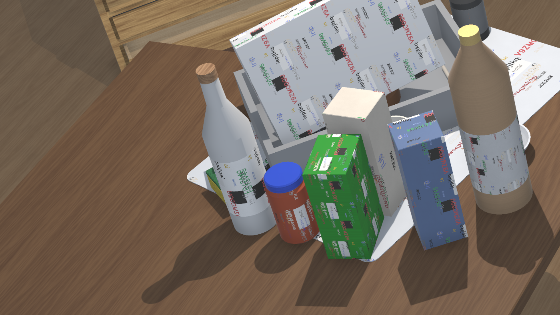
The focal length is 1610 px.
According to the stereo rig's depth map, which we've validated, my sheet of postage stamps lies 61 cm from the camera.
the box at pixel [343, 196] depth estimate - 236 cm
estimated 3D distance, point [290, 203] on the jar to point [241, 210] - 11 cm
